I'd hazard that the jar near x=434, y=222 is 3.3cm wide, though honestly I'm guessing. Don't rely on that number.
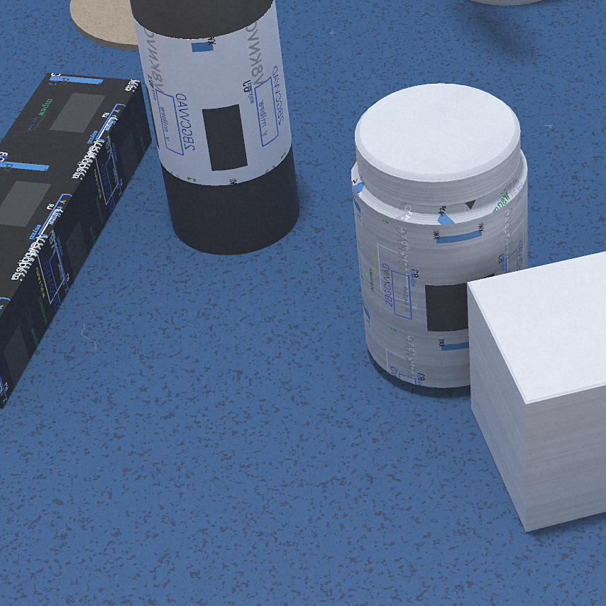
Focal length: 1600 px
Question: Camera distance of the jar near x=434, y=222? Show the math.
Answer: Actual span ≈ 6.7 cm
Edges: (356, 235), (527, 235)
Span in pixels = 527 - 356 = 171 px
Depth = focal length × actual span / span in pixels = 1600 × 6.7 / 171 = 62.7 cm
